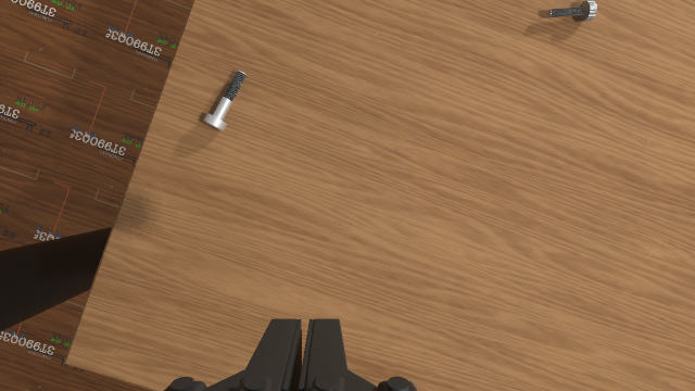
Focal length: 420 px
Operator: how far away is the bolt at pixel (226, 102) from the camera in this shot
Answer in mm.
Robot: 293 mm
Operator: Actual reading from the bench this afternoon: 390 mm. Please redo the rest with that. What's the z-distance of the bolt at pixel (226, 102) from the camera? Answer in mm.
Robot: 390 mm
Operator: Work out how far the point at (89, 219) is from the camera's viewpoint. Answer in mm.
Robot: 1308 mm
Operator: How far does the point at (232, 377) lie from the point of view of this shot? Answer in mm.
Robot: 127 mm
